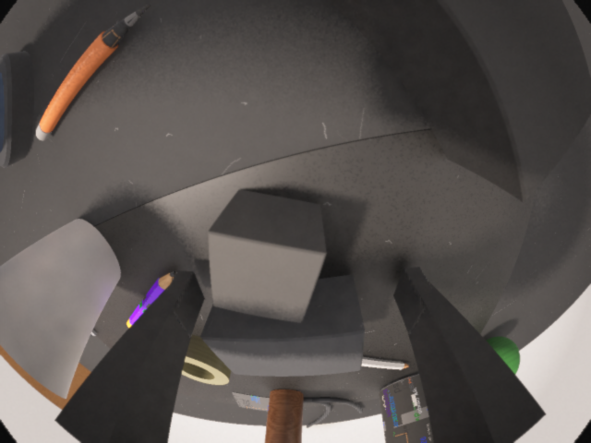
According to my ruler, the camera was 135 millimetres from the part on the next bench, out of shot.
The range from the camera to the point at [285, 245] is 55 millimetres.
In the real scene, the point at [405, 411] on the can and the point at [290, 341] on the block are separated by 175 millimetres, point to point.
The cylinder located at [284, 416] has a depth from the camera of 150 millimetres.
